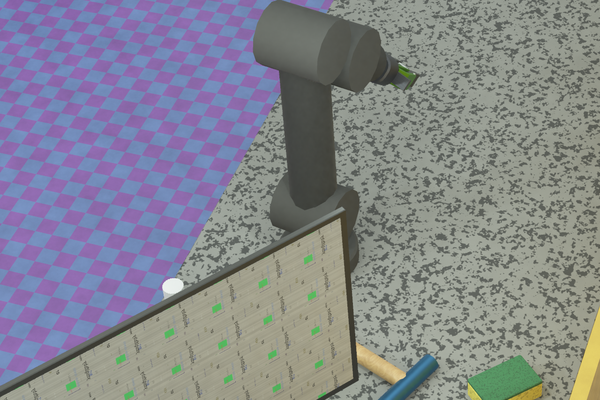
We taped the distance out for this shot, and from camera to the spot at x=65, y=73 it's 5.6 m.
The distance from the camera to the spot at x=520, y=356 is 3.29 m.
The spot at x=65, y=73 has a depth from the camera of 5.6 m.
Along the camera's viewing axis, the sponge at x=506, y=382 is 3.25 m out.
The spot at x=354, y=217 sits 3.5 m from the camera.
